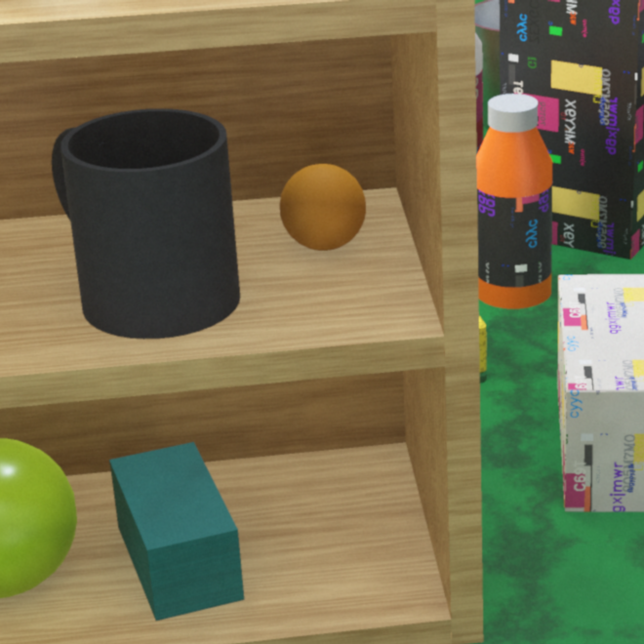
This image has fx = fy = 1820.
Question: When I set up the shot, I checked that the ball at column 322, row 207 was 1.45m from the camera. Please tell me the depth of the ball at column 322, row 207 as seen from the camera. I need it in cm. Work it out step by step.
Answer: Distance = 145.0 cm (as stated)
There's nothing to calculate: the depth is 145.0 cm.
